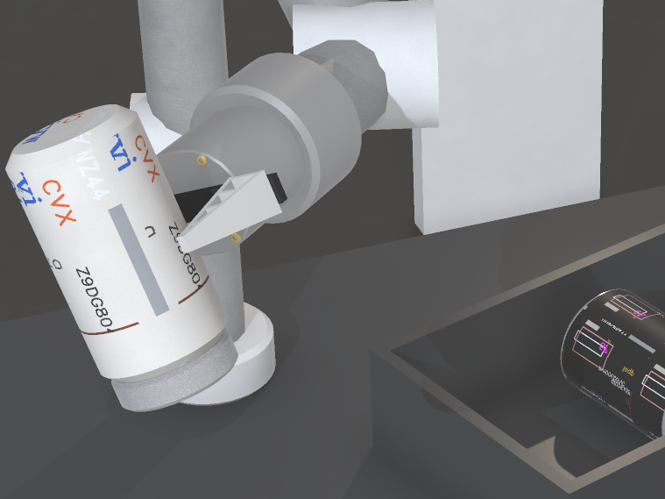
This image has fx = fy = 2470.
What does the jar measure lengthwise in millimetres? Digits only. 137
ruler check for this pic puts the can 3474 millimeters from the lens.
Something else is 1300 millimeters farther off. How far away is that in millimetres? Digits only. 4774
